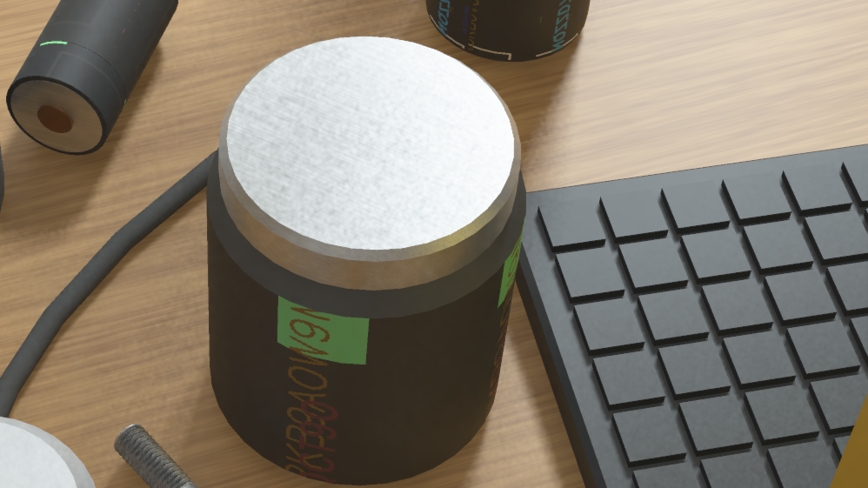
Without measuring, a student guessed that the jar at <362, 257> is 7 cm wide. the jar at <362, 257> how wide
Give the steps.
Distance from the camera: about 54.0 cm
Edges: (208, 260), (517, 260)
Size in the image = 517 - 208 = 309 px
Focal length: about 2130 px
Actual size = distance from the camera * size in the image / focal length = 54.0 * 309 / 2130 = 7.8 cm
